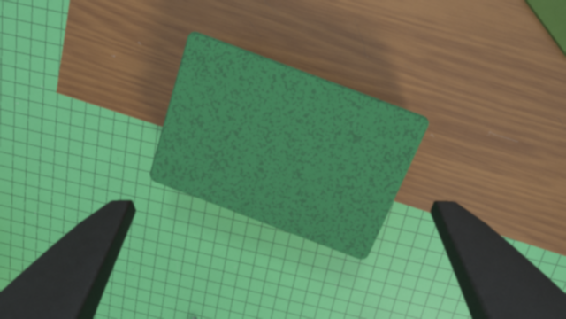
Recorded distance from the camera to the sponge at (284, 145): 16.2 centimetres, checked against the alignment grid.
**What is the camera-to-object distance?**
16.2 centimetres

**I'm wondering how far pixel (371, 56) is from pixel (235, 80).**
7.2 centimetres

